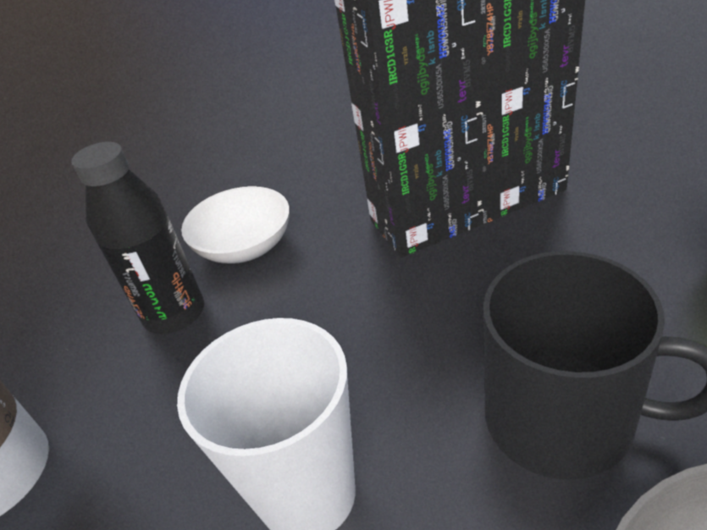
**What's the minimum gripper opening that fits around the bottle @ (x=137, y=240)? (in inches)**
1.9 in.

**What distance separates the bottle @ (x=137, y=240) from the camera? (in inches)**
16.1 in.

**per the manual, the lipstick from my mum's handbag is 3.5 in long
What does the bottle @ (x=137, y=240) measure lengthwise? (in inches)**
5.6 in.

